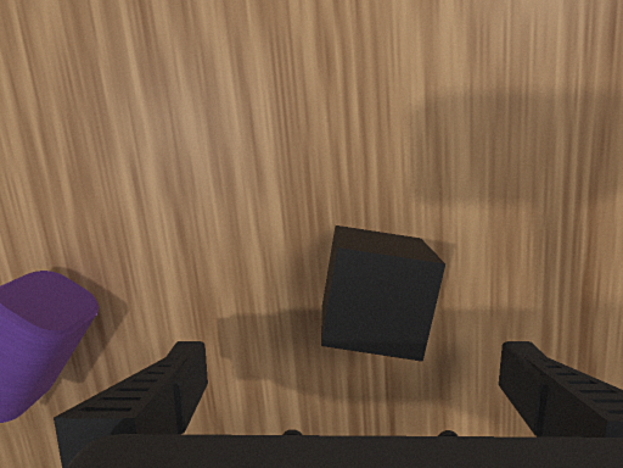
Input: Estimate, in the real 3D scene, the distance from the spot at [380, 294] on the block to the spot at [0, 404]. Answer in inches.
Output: approx. 5.4 inches
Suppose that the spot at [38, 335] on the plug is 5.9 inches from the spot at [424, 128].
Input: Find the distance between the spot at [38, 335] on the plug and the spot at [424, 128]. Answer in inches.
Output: 5.9 inches
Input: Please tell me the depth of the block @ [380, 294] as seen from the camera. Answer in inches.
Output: approx. 5 inches
